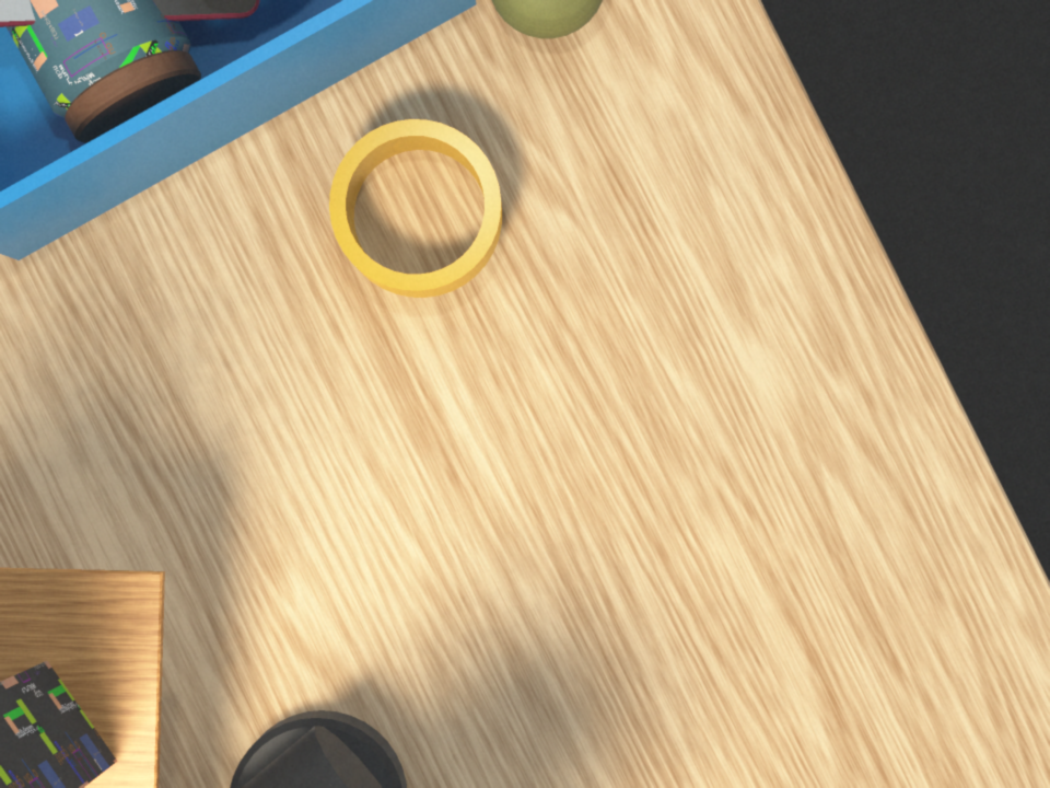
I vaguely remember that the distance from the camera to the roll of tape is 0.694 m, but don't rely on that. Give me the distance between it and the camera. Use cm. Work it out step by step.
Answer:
Actual size ≈ 9.7 cm
Edges: (355, 144), (480, 270)
Apparent size = √((480 - 355)² + (270 - 144)²) = 177 px
Focal length ≈ 1770 px
Distance from the camera = focal length × actual size / apparent size = 1770 × 9.7 / 177 = 97.0 cm
